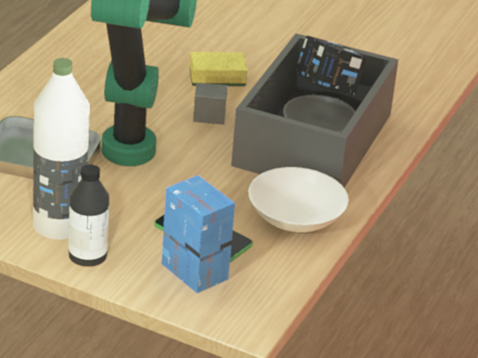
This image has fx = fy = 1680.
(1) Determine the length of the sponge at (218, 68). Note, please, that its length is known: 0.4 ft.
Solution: 0.4 ft
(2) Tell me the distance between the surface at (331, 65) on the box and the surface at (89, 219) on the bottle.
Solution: 2.2 ft
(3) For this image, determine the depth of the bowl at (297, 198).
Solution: 10.6 ft
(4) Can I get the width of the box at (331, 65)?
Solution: 0.3 ft
